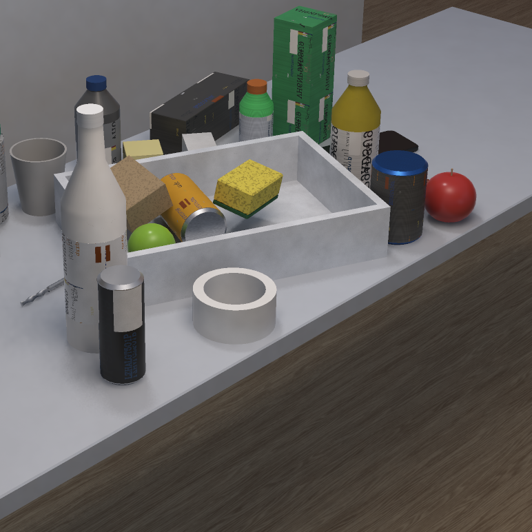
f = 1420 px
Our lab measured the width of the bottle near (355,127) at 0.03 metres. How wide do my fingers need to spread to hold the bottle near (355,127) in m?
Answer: 0.03 m
